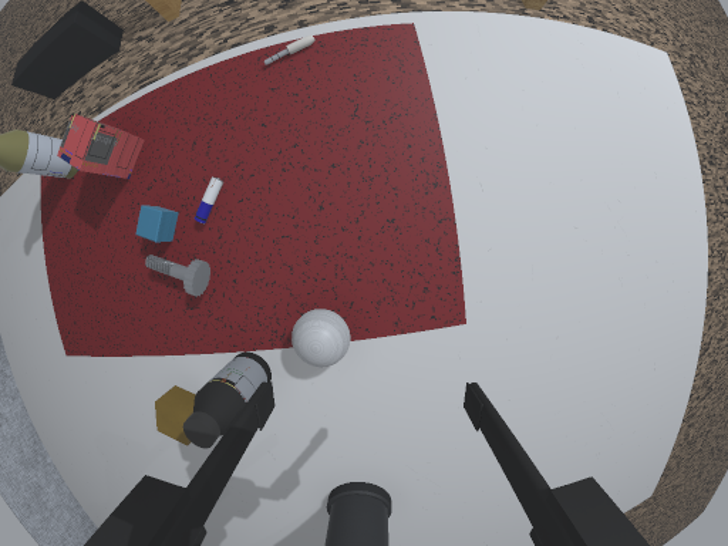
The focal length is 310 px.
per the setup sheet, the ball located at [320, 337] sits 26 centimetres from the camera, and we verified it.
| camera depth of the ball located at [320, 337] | 26 centimetres |
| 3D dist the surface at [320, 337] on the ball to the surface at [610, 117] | 43.5 centimetres |
